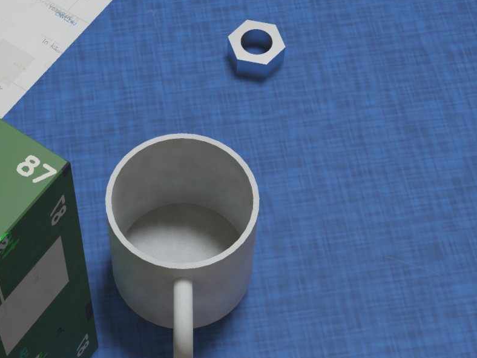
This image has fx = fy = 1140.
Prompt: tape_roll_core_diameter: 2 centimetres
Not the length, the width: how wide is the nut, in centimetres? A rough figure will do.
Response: 4 centimetres

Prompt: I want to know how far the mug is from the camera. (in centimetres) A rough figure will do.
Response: 66 centimetres

